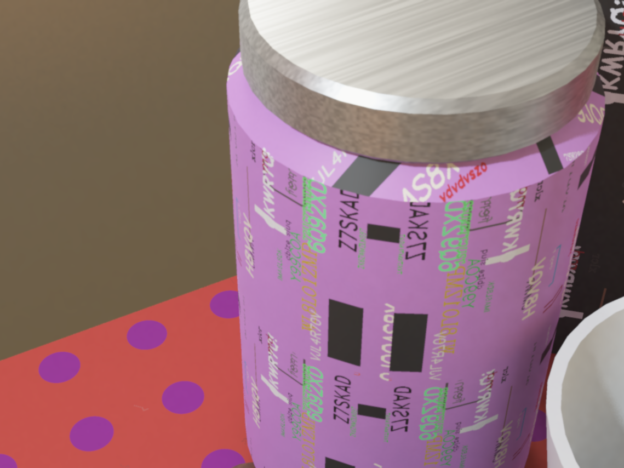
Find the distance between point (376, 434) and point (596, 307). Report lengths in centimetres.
The distance is about 10.1cm.

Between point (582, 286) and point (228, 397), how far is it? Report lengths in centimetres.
About 10.9cm.

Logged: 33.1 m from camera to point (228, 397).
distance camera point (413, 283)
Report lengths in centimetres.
About 22.3cm.

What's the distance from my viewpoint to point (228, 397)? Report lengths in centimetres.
About 33.1cm, going by the photo. Is 33.1 m a typo?

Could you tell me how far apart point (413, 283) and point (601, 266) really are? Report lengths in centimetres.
About 11.2cm apart.

